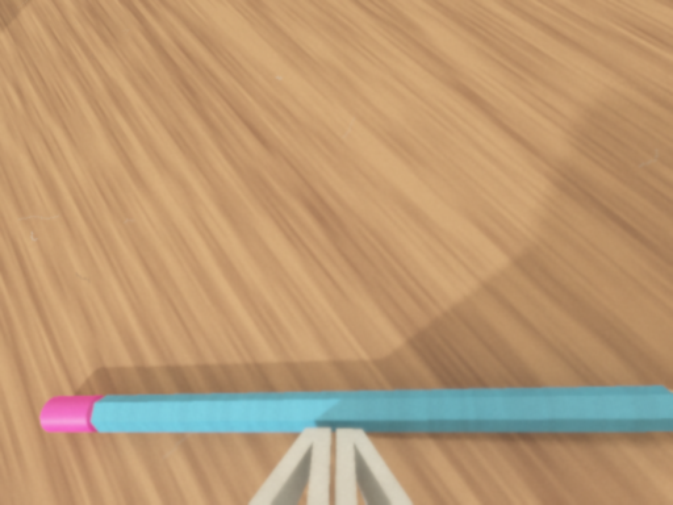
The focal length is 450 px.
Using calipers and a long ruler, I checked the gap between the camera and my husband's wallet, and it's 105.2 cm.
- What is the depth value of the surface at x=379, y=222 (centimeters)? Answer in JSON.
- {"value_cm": 10.3}
